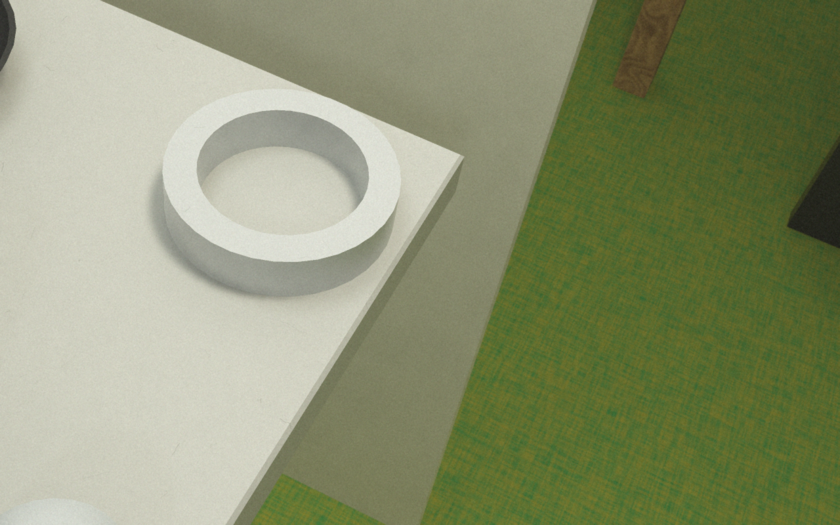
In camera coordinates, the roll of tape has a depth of 443 mm.
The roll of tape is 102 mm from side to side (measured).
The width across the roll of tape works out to 102 mm.
